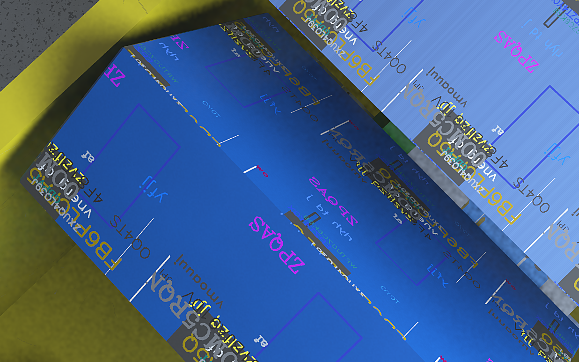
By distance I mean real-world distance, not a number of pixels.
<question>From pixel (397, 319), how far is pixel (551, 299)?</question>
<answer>11.9 centimeters</answer>
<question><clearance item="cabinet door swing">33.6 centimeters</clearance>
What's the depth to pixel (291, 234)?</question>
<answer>36.2 centimeters</answer>
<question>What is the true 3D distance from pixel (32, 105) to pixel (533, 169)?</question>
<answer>15.5 centimeters</answer>
